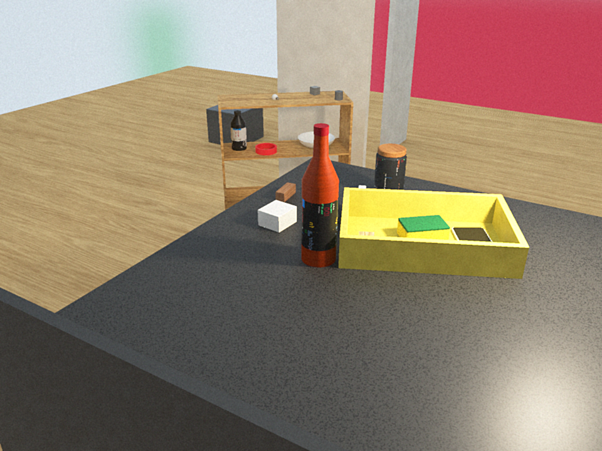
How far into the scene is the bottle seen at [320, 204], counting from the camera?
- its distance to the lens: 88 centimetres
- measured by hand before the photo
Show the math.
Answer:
Depth = 88.0 cm (from the question)
No estimate is needed, so the answer is 88.0 cm.
